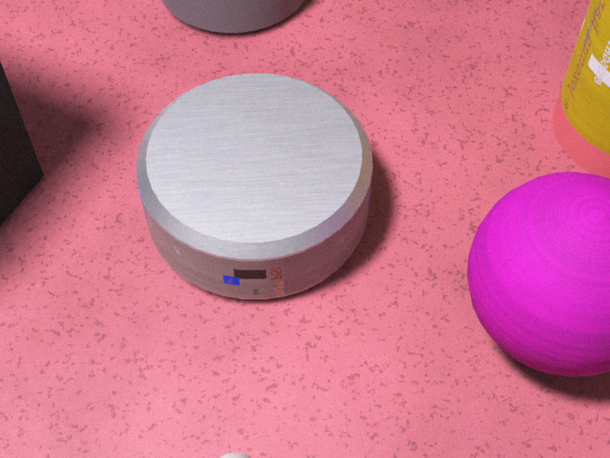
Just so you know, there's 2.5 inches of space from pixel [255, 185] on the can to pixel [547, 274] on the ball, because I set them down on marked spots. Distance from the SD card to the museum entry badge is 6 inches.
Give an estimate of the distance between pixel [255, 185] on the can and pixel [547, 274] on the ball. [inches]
2.5 inches, going by the figure you gave.
